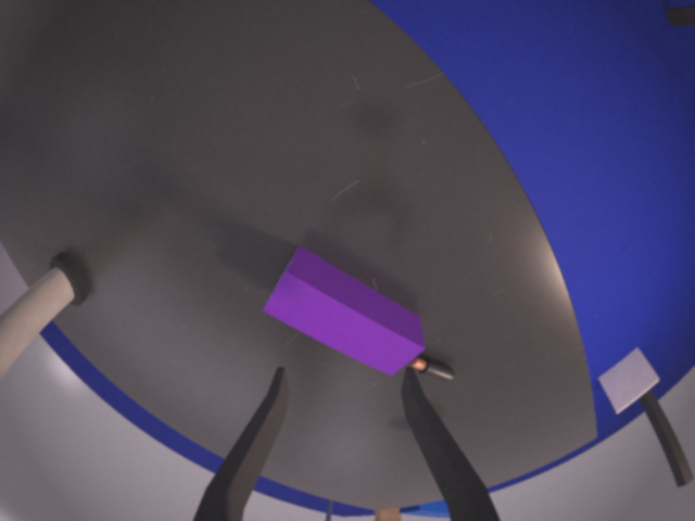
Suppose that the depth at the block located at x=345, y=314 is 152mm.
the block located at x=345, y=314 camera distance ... 152mm.
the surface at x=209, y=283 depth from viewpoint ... 192mm.
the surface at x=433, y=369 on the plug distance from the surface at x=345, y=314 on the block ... 100mm.
